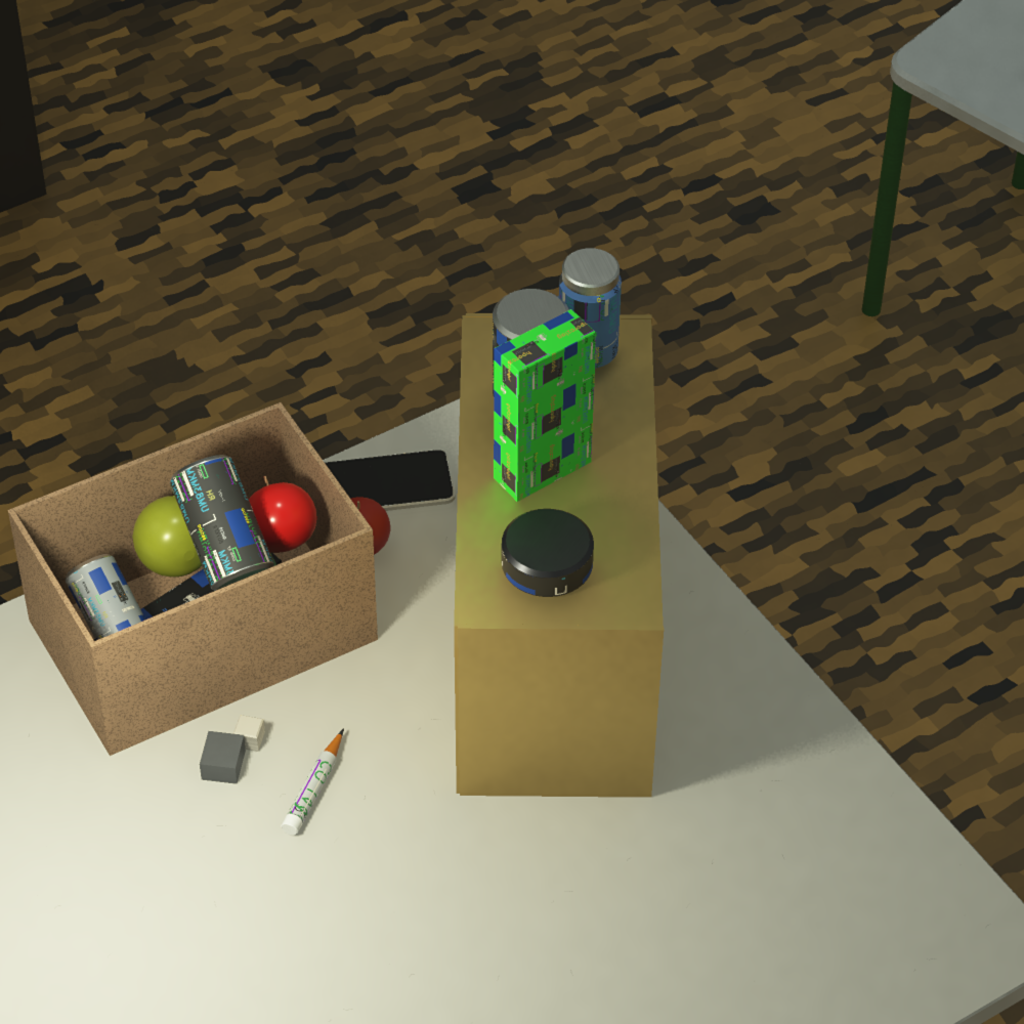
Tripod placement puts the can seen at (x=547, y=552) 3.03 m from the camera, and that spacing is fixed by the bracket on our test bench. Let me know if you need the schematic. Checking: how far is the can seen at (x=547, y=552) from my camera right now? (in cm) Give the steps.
Depth ≈ 303.0 cm (from the question)
No estimate is needed, so the answer is 303.0 cm.
